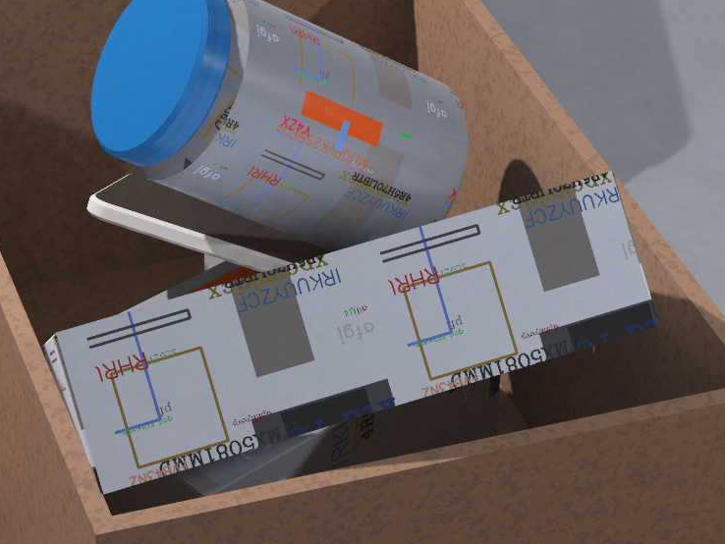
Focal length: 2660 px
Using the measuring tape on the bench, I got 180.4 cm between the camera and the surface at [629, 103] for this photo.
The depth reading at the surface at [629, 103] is 180.4 cm.
